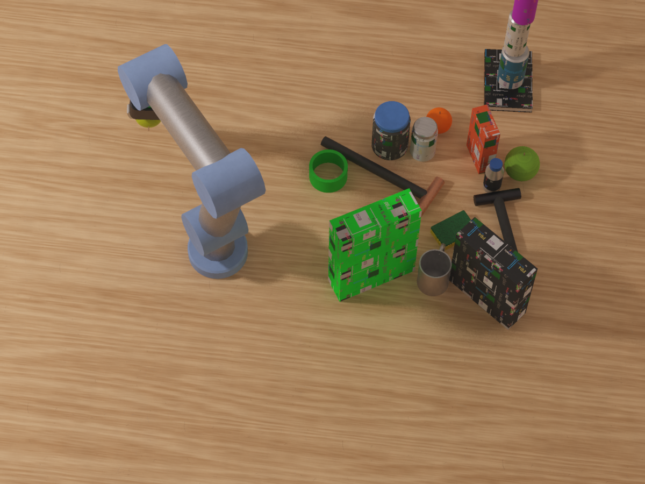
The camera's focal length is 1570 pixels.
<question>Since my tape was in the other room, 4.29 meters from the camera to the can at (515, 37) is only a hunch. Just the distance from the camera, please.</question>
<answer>approx. 3.7 meters</answer>
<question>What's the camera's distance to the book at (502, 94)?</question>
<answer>approx. 3.87 meters</answer>
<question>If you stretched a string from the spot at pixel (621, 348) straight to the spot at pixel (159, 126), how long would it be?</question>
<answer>approx. 1.23 meters</answer>
